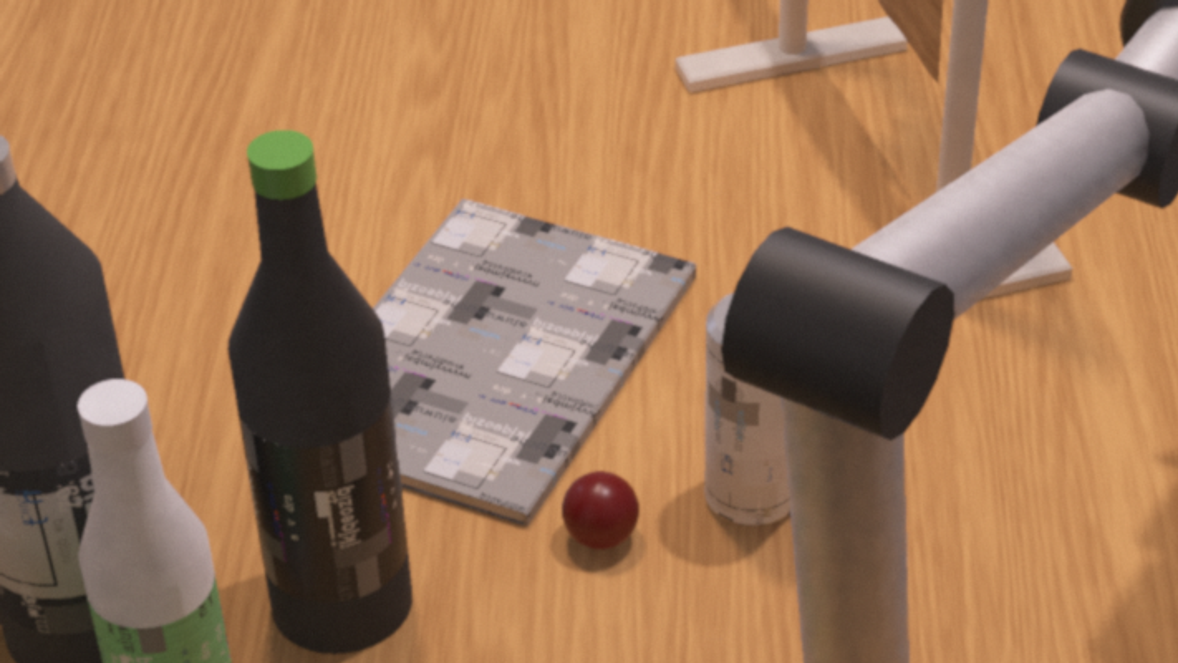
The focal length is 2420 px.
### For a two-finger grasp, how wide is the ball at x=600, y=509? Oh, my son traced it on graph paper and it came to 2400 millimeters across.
Roughly 41 millimeters. The 2400 millimeters figure must have the wrong number or unit.

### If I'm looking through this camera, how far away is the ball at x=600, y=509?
Approx. 1304 millimeters.

